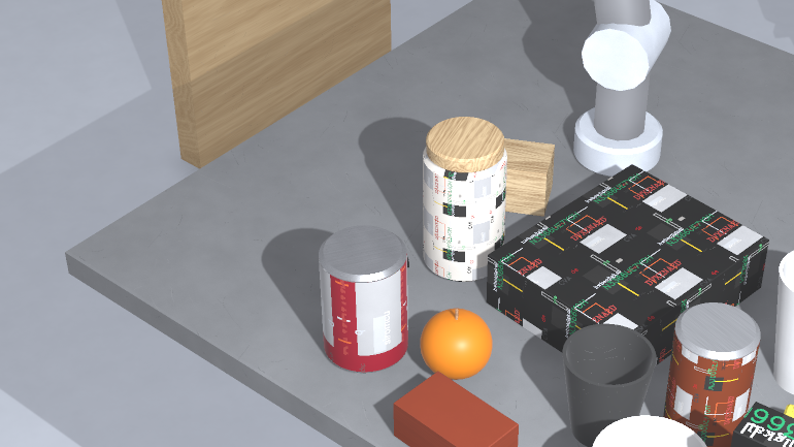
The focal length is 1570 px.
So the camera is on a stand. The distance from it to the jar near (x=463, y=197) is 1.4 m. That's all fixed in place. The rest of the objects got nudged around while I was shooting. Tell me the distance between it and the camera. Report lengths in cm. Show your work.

Distance from the camera ≈ 140.0 cm (your figure)
So the depth is 140.0 cm.
